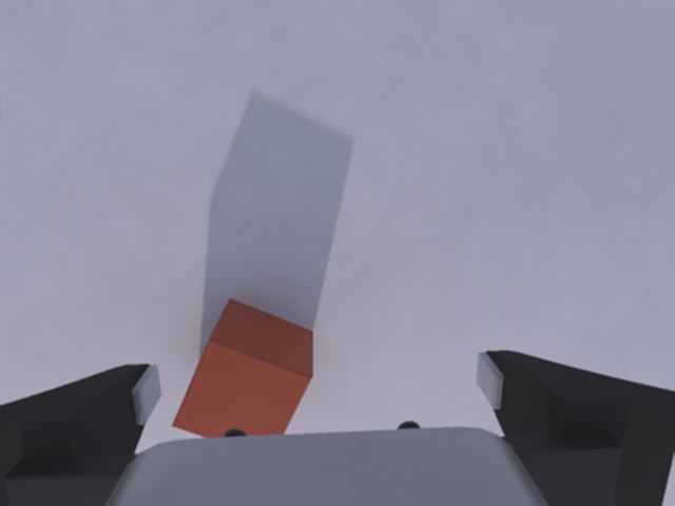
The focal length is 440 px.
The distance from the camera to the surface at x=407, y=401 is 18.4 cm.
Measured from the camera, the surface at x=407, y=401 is 18.4 cm away.
